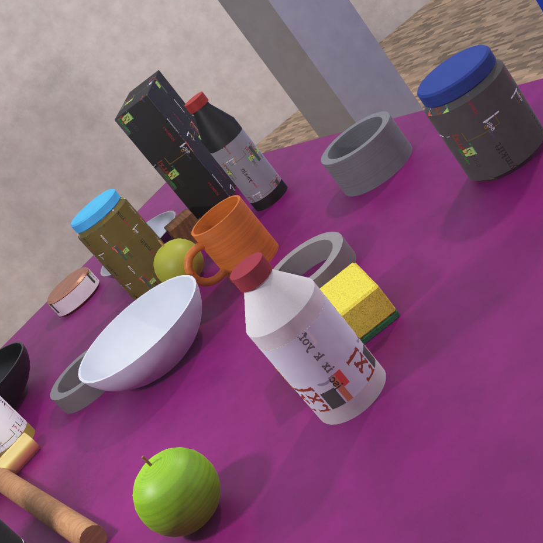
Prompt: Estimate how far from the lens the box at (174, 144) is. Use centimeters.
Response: Relative to the camera, the box at (174, 144) sits at a depth of 127.6 centimeters.

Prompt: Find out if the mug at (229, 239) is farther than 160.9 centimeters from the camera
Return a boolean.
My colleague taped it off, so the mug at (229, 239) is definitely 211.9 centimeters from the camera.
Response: true

